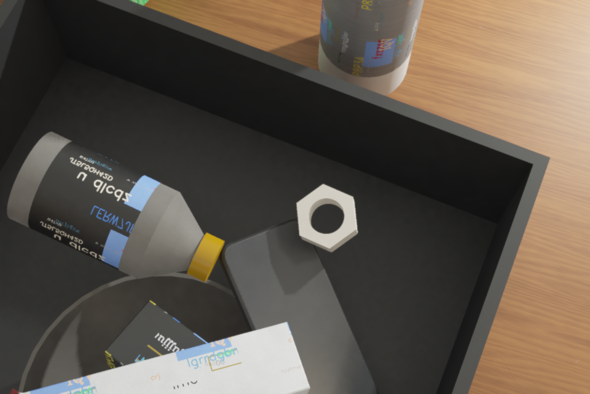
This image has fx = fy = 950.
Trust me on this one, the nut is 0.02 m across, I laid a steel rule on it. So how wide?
0.02 m
